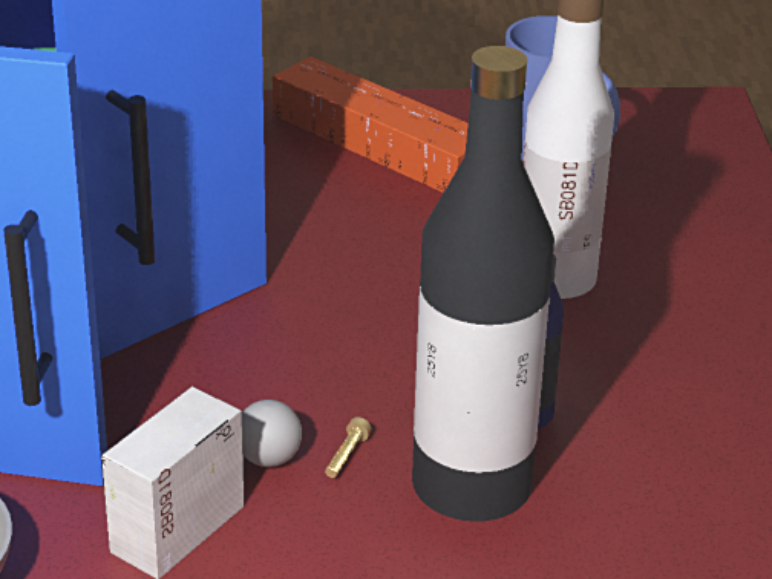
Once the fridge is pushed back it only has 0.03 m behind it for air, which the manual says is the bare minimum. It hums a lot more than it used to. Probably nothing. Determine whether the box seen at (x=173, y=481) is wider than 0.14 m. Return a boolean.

false

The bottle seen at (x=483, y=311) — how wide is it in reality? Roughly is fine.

0.07 m

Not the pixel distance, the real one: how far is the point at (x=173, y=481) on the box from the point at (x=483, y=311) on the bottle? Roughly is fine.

0.21 m

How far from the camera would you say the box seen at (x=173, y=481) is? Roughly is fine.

1.05 m

